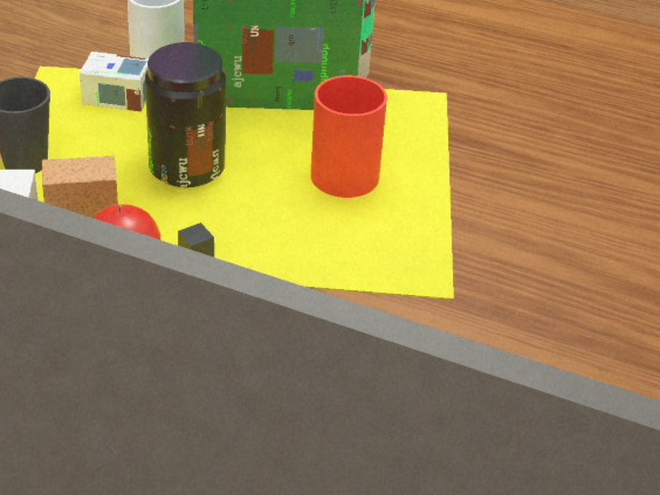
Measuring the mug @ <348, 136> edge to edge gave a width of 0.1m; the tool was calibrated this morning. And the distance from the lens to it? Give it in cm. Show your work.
True size ≈ 10.0 cm (from the question)
Opposite edges: (312, 133), (382, 139)
Size in the image = √((382 - 312)² + (139 - 133)²) = 70 px
Focal length ≈ 1260 px
Depth = focal length × true size / size in the image = 1260 × 10.0 / 70 = 180.0 cm
